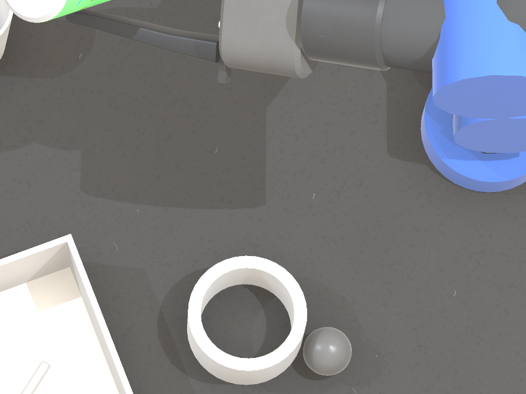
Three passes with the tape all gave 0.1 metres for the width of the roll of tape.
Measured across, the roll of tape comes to 0.1 metres.
